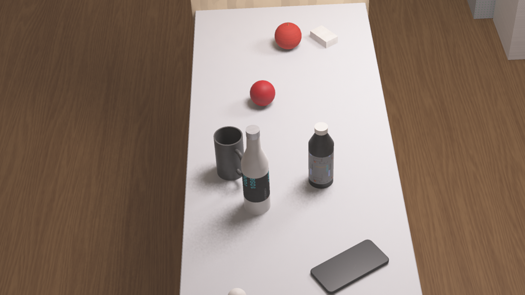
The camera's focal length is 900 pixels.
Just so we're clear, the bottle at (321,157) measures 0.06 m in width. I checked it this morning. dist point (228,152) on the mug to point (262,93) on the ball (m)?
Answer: 0.29 m.
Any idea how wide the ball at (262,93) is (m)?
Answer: 0.07 m.
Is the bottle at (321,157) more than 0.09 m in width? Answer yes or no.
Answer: No.
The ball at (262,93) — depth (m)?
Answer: 2.41 m.
